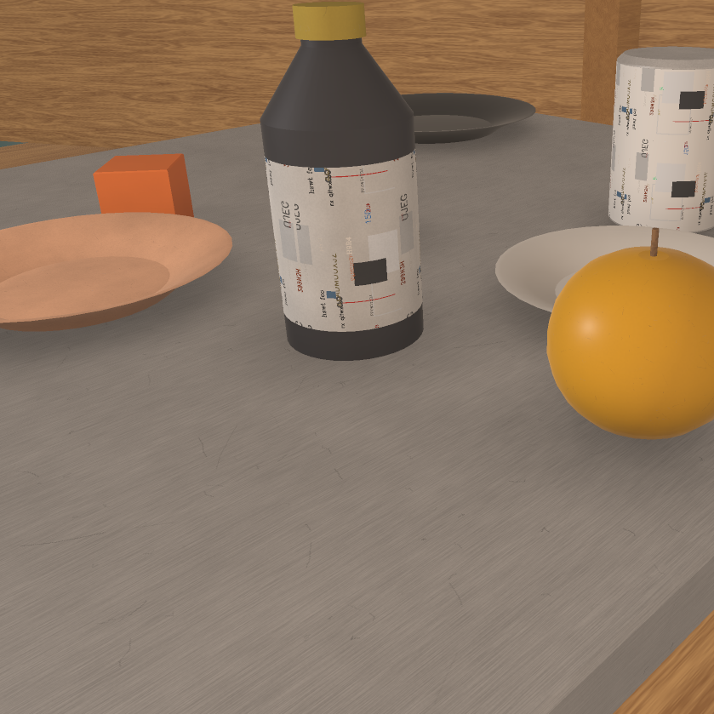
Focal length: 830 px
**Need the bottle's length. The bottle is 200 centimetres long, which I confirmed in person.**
About 15.5 centimetres, going by the photo. Is 200 centimetres a typo?

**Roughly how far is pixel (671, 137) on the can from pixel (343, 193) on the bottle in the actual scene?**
23.9 centimetres.

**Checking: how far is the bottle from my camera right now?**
35.2 centimetres.

